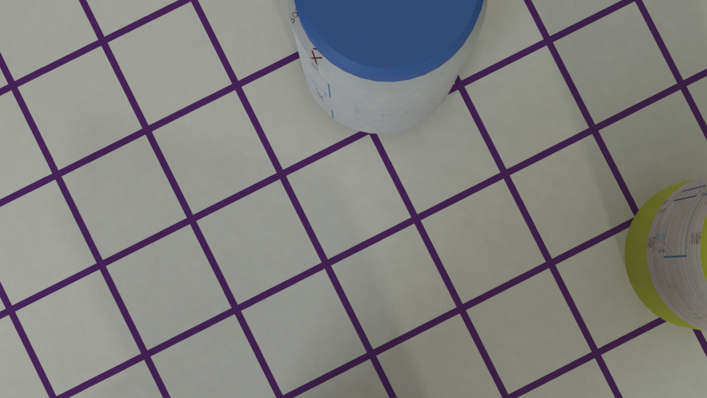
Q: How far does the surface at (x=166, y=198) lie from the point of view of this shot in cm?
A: About 52.6 cm.
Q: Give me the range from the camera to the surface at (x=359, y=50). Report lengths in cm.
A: About 38.4 cm.
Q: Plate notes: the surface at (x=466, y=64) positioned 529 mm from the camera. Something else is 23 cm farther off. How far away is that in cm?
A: 75.9 cm.
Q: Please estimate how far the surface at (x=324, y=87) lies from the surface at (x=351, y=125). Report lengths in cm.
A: About 6.7 cm.
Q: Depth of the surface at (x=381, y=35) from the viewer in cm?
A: About 38.4 cm.
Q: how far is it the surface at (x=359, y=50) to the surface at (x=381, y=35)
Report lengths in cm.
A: About 0.8 cm.
